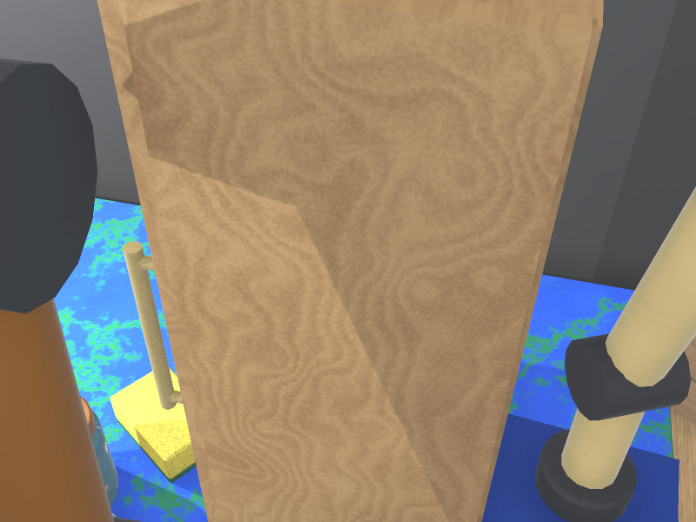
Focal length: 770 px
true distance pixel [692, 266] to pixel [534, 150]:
213 mm.
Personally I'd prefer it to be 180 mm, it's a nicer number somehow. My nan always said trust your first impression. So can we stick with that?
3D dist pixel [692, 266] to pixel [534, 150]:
213 mm.
